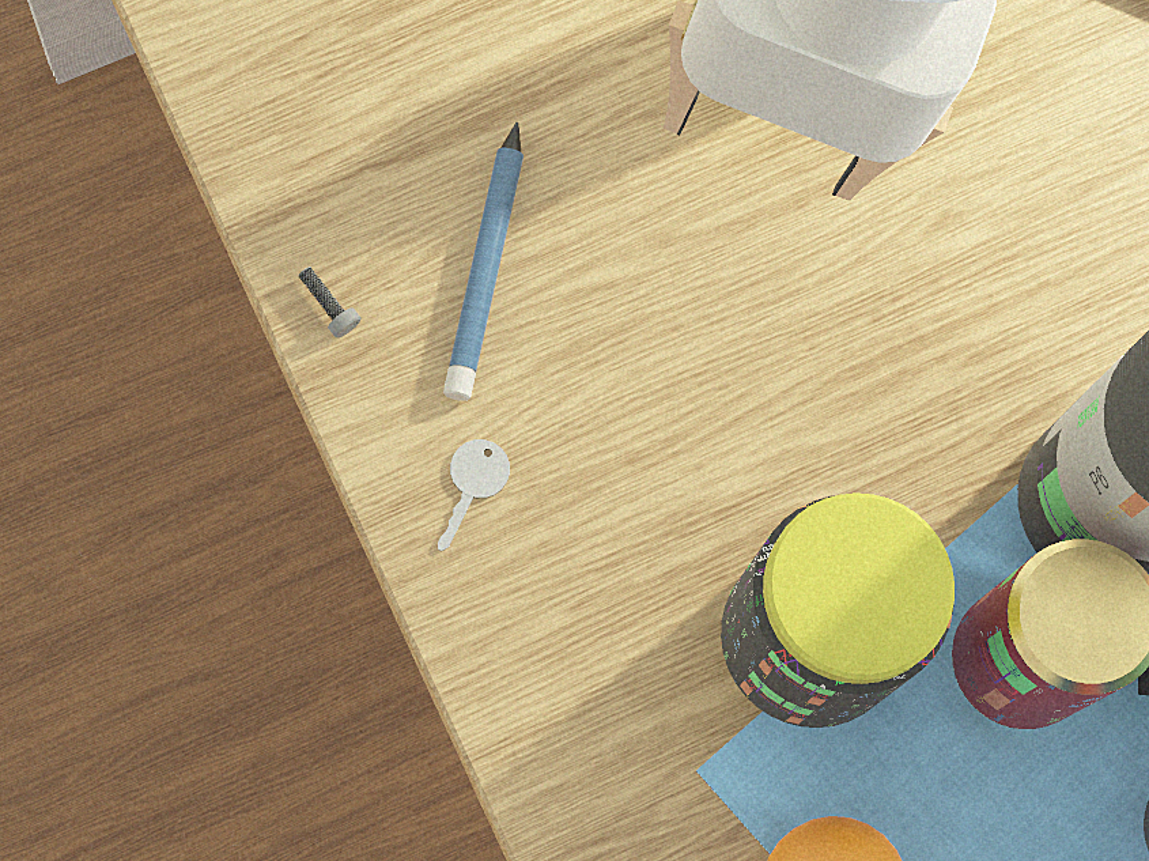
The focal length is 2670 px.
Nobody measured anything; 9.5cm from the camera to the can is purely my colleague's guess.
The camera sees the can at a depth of 111.1cm.
